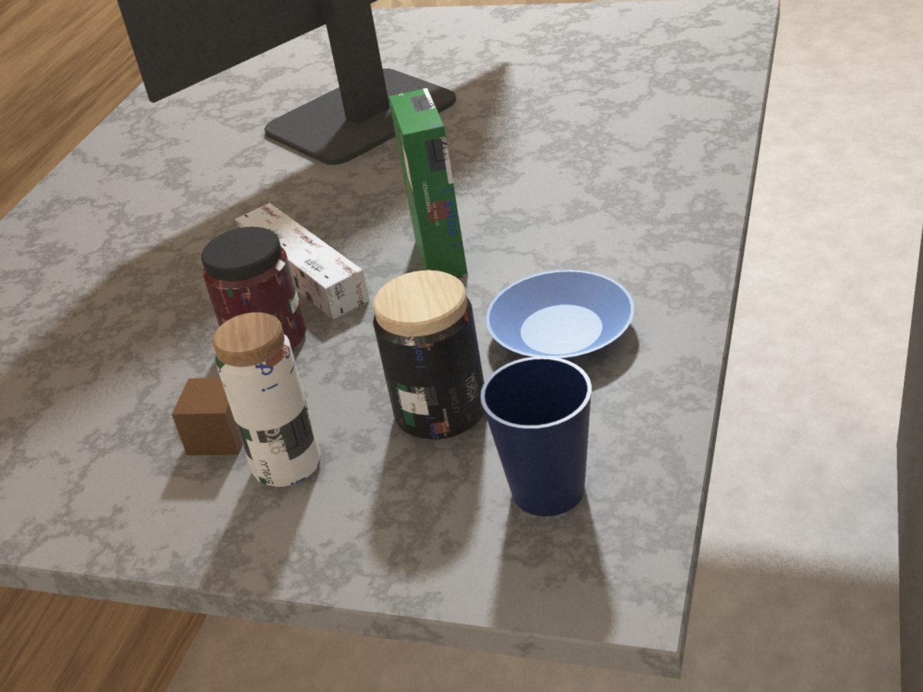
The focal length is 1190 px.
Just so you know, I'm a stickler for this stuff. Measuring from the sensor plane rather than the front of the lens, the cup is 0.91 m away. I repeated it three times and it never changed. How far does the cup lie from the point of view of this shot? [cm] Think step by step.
Distance = 91.0 cm (your figure)
So the depth is 91.0 cm.
